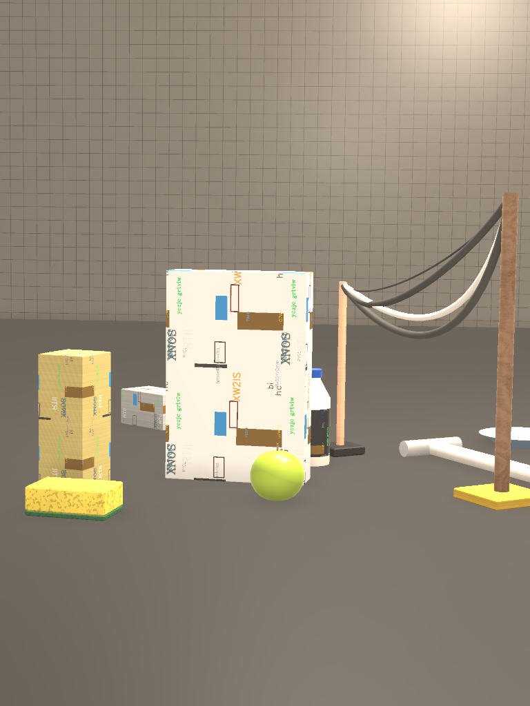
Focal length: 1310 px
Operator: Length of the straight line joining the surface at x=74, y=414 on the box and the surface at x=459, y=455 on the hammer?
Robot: Measured in 3D, the distance from the surface at x=74, y=414 on the box to the surface at x=459, y=455 on the hammer is 67.3 cm.
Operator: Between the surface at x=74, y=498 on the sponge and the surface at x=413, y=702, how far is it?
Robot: The surface at x=74, y=498 on the sponge and the surface at x=413, y=702 are 74.1 cm apart.
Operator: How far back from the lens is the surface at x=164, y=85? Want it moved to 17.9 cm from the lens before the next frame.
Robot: The surface at x=164, y=85 is at a depth of 497.2 cm.
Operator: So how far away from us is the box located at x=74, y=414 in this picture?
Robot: The box located at x=74, y=414 has a depth from the camera of 177.3 cm.
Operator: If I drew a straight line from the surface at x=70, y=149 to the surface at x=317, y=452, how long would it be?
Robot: Measured in 3D, the distance from the surface at x=70, y=149 to the surface at x=317, y=452 is 319 cm.
